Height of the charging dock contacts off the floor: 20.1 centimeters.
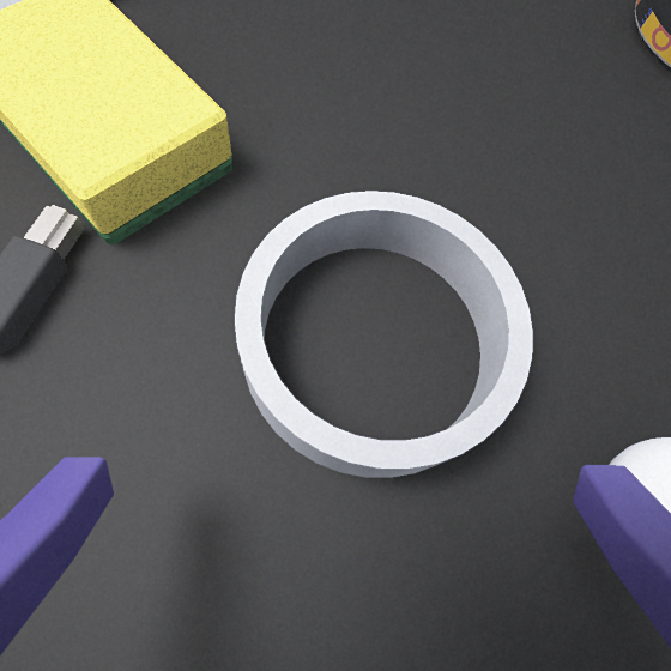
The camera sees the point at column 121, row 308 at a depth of 16.8 centimeters.
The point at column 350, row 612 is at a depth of 14 centimeters.
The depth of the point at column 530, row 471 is 16 centimeters.
